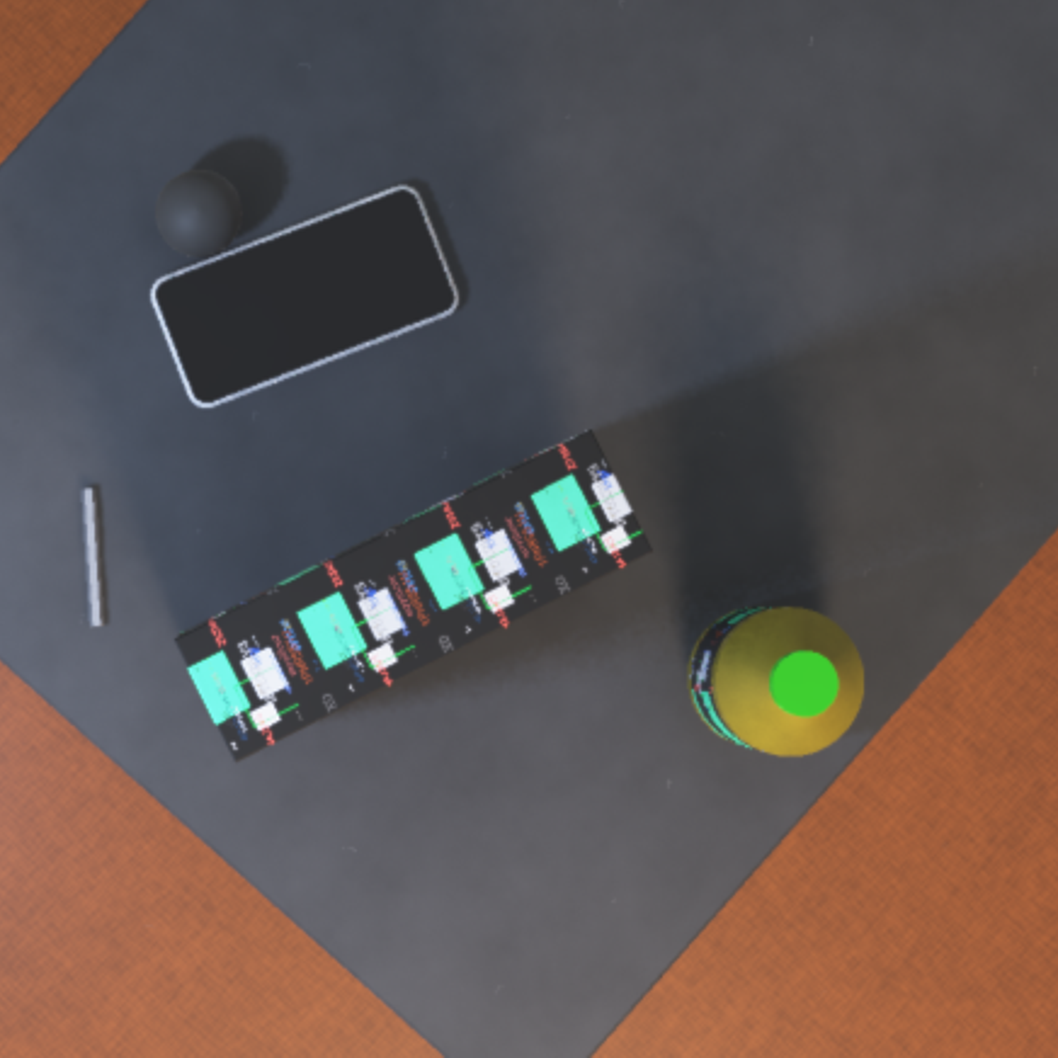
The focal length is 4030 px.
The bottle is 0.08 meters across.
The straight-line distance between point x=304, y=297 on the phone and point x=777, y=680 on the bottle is 0.38 meters.
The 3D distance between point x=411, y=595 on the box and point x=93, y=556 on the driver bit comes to 0.37 meters.
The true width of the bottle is 0.08 meters.
